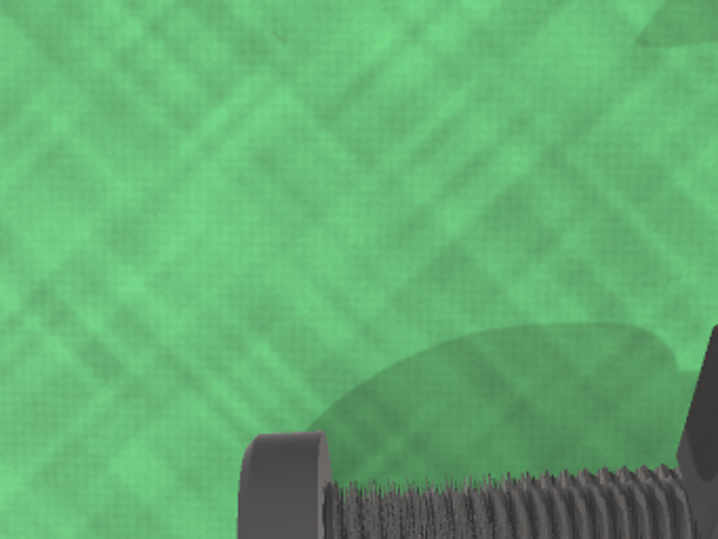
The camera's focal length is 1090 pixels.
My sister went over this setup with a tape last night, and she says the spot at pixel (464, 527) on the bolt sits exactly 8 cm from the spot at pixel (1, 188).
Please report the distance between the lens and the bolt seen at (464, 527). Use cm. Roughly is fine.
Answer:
Approximately 14 cm
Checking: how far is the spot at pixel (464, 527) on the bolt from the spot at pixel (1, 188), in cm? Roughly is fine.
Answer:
8 cm
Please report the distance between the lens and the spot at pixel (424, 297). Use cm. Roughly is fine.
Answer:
Approximately 16 cm
